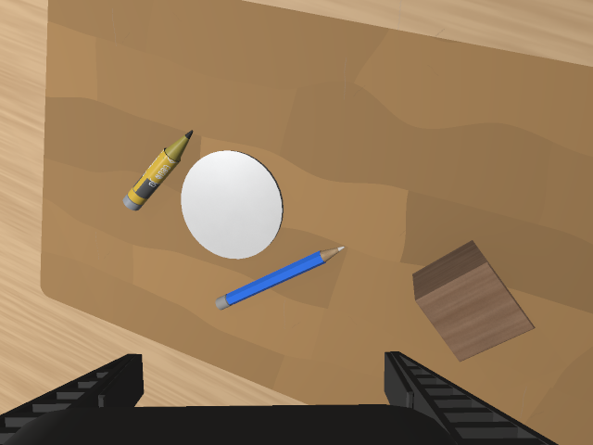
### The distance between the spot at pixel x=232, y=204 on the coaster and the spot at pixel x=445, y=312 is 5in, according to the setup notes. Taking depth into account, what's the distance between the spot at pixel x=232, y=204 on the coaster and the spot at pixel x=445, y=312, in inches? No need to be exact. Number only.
5

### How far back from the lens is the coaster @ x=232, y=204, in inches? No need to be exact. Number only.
8

